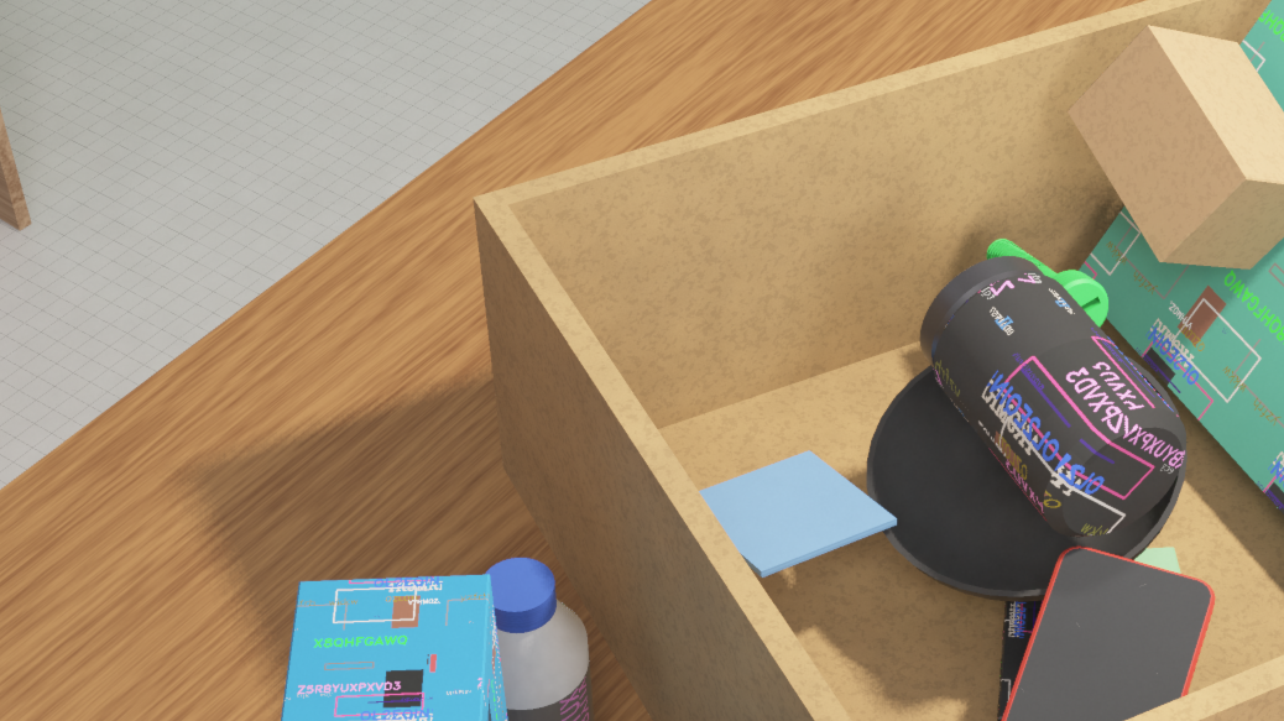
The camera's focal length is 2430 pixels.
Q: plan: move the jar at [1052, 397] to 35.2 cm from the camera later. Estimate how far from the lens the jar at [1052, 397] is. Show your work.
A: Real size ≈ 7.0 cm
Edge pixels: (987, 444), (1113, 345)
Size in the image = √((1113 − 987)² + (444 − 345)²) = 160 px
Depth = focal length × real size / size in the image = 2430 × 7.0 / 160 = 106.3 cm
